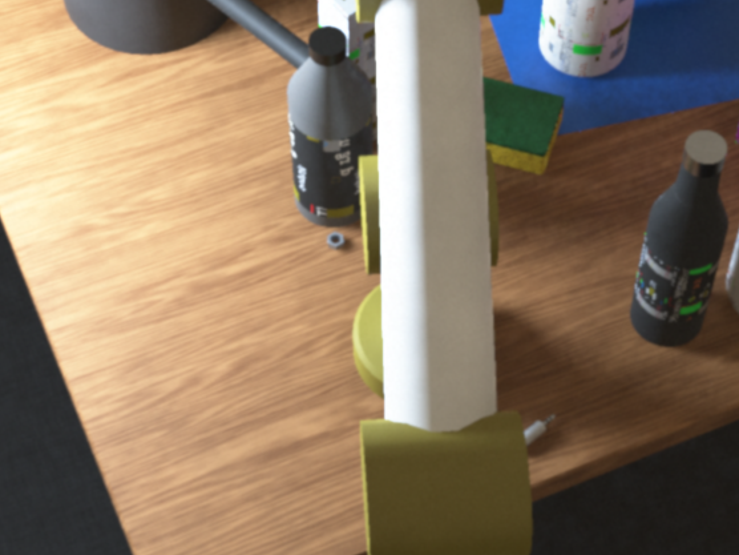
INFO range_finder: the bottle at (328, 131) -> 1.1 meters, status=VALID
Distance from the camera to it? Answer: 1.1 meters.
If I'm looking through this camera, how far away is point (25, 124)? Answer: 1.23 meters.
